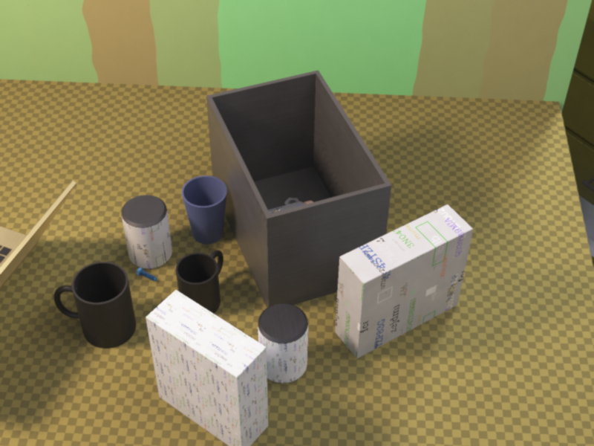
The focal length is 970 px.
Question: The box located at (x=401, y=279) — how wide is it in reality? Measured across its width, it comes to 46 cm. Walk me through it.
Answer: Real size = 46.0 cm (your figure)
Answer: 46.0 cm
